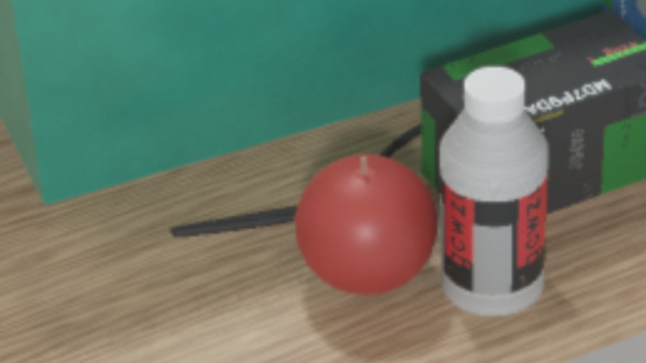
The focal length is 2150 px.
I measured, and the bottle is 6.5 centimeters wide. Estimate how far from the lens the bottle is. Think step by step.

Actual size = 6.5 cm (your figure)
Endpoints: (441, 191), (545, 191)
Apparent size = 545 - 441 = 104 px
Distance = focal length × actual size / apparent size = 2150 × 6.5 / 104 = 134.4 cm
